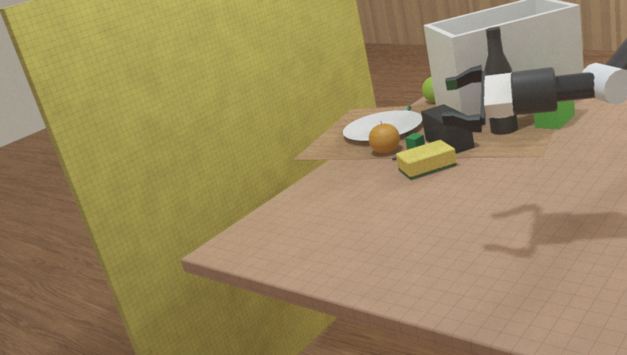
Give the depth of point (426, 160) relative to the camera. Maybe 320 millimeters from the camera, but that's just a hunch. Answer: The depth is 1339 millimeters.
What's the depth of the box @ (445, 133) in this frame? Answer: Looks like 1403 millimeters.
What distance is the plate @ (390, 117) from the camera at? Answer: Roughly 1706 millimeters.
